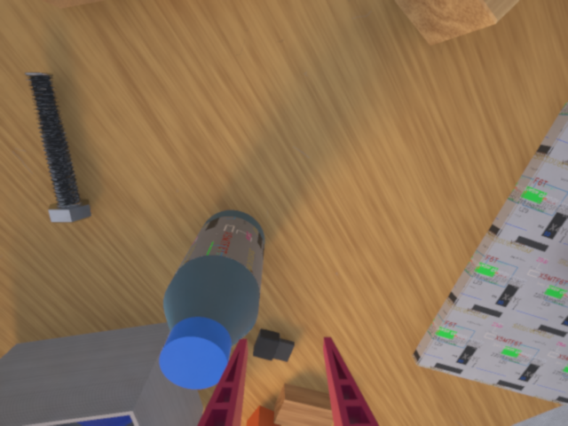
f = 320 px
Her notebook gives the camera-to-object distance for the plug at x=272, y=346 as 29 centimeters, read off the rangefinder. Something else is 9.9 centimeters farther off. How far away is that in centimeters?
38.9 centimeters.
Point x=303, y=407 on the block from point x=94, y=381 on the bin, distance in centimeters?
18.6 centimeters.
